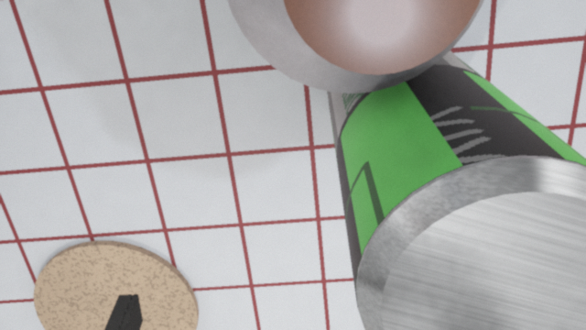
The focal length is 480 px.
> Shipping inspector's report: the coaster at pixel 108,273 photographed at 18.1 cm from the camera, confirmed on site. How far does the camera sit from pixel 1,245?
The range from the camera to pixel 1,245 is 18 cm.
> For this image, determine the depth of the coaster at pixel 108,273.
The distance from the camera to the coaster at pixel 108,273 is 18.1 cm.
